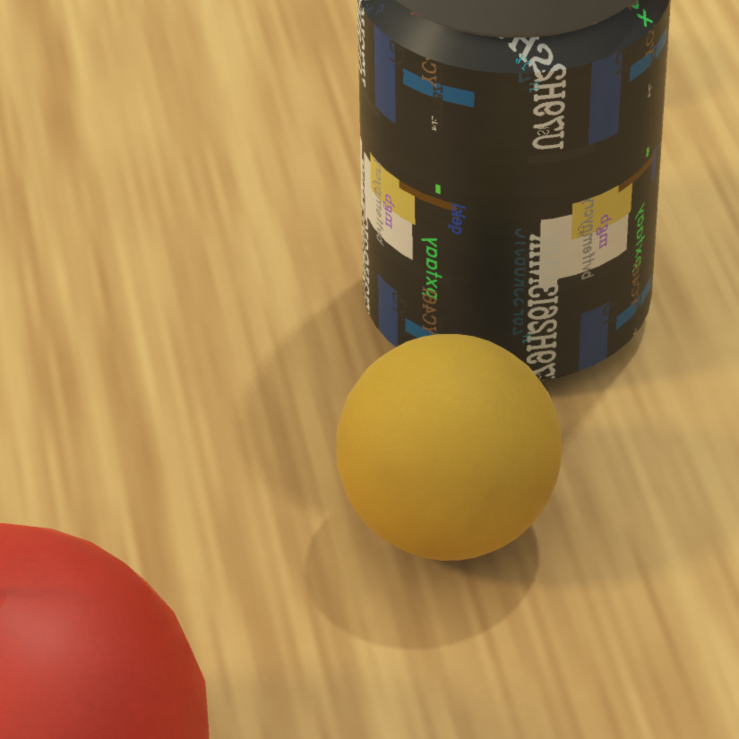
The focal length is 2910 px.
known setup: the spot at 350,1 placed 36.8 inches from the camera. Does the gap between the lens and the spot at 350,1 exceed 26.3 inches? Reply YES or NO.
YES
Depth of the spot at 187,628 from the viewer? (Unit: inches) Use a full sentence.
In camera coordinates, the spot at 187,628 has a depth of 28.6 inches.
